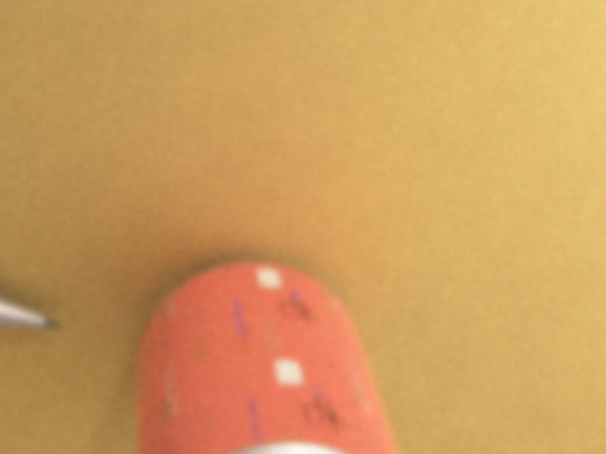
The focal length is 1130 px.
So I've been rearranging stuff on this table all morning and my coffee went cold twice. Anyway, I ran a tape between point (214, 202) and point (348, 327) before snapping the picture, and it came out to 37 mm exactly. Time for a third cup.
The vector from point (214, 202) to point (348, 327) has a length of 37 mm.
